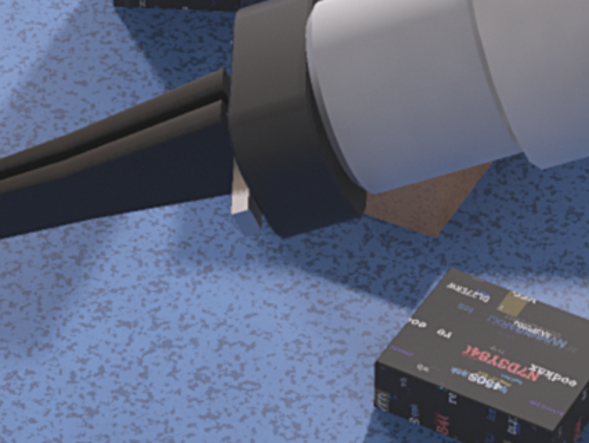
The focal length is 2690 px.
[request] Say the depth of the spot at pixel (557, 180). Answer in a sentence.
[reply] The camera sees the spot at pixel (557, 180) at a depth of 129 centimetres.
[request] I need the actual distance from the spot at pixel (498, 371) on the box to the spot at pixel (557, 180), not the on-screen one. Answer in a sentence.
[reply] The spot at pixel (498, 371) on the box and the spot at pixel (557, 180) are 17 centimetres apart.
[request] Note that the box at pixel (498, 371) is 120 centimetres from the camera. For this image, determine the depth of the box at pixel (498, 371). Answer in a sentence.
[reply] Along the camera's viewing axis, the box at pixel (498, 371) is 120 centimetres out.
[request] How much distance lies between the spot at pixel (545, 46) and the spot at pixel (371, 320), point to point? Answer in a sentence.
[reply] A string stretched from the spot at pixel (545, 46) to the spot at pixel (371, 320) would measure 48 centimetres.
